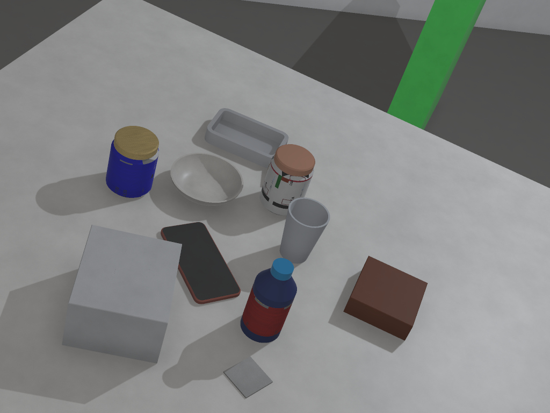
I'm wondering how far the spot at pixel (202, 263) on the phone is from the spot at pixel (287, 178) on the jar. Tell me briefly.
Estimated: 20.2 cm.
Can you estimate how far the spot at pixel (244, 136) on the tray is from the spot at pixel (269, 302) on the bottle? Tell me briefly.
approx 47.5 cm
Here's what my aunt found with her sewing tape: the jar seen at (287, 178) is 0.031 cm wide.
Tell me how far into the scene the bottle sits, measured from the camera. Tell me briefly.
Maybe 116.5 cm.
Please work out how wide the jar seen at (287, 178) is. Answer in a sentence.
Roughly 7.1 cm. The 0.031 cm figure must have the wrong number or unit.
